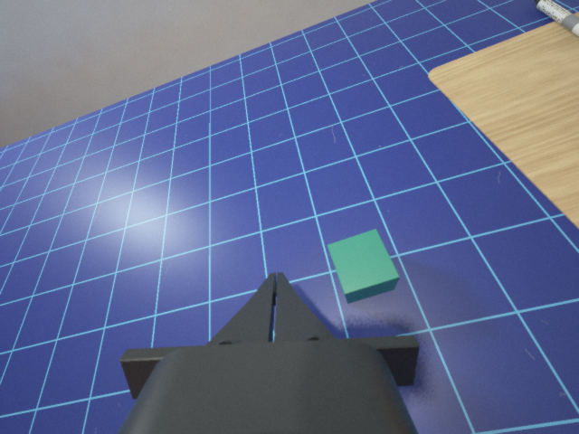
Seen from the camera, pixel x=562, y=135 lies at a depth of 21 cm.
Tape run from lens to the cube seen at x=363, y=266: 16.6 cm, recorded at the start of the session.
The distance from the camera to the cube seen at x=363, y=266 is 16.6 cm.
